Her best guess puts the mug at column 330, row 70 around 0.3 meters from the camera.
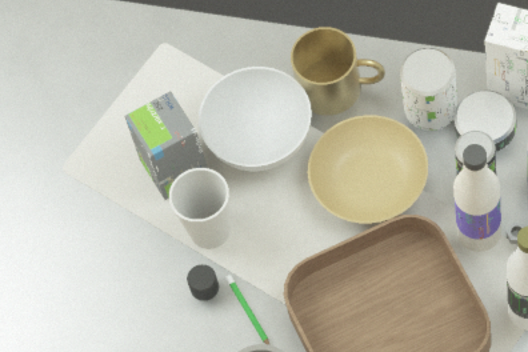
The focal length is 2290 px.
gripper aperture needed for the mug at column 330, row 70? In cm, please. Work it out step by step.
Distance ~ 313.8 cm
Endpoints: (300, 36), (356, 99)
Apparent span = sqrt((356 - 300)**2 + (99 - 36)**2) = 84 px
Real span = distance * apparent span / focal length = 313.8 * 84 / 2290 = 11.5 cm
